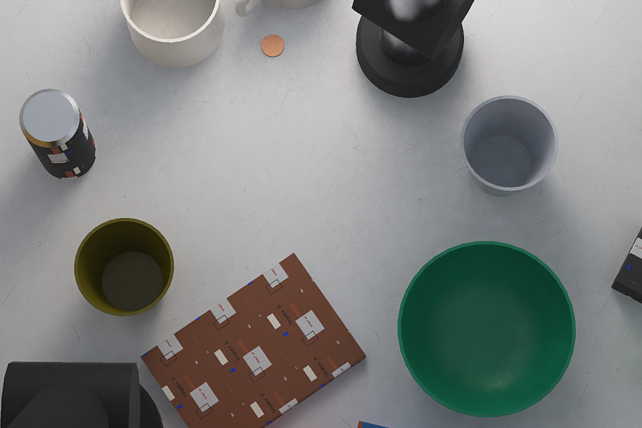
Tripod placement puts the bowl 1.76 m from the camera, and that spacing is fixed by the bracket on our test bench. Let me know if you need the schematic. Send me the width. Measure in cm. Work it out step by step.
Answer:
Depth = 176.0 cm (from the question)
Endpoints: (398, 329), (575, 329)
Size in pixels = 575 - 398 = 177 px
Focal length ≈ 1960 px
Real size = depth · size in pixels / focal length = 176.0 · 177 / 1960 = 15.9 cm
